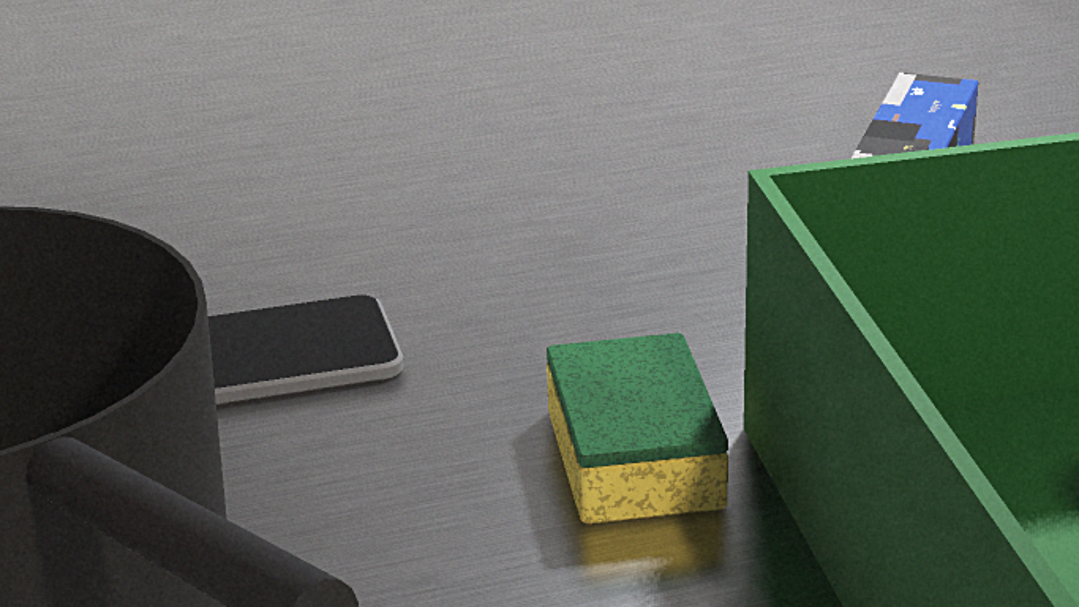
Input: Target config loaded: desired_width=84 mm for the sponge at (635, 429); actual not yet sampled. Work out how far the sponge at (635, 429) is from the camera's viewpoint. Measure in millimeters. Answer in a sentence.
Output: The sponge at (635, 429) has a depth from the camera of 875 mm.
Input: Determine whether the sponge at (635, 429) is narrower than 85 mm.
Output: Yes.
